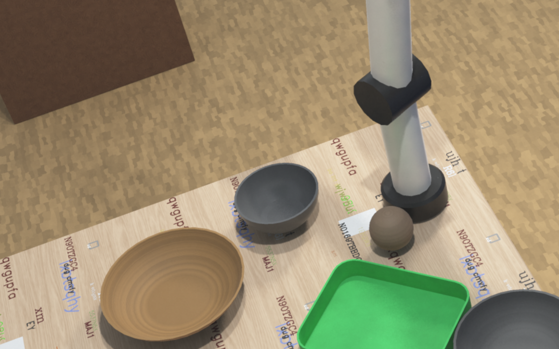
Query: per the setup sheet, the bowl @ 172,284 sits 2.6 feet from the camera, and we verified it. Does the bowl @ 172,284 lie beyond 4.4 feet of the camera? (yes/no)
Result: no
